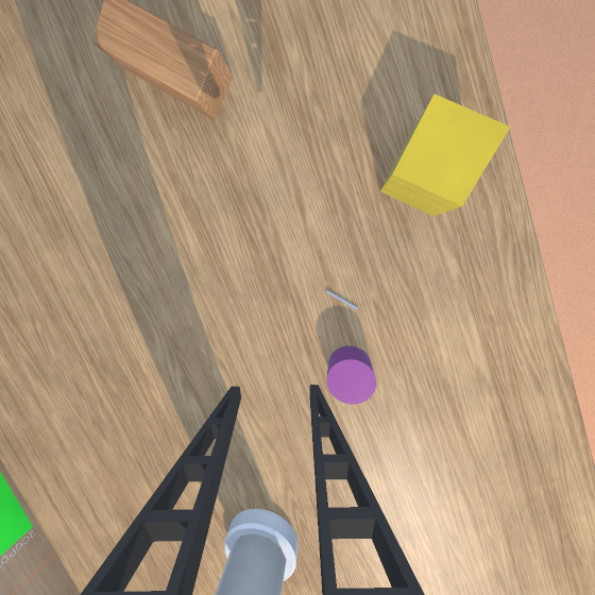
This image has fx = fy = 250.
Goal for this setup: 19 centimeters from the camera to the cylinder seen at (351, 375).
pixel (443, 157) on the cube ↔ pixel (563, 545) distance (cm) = 39.6
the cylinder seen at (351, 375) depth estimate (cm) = 21.8
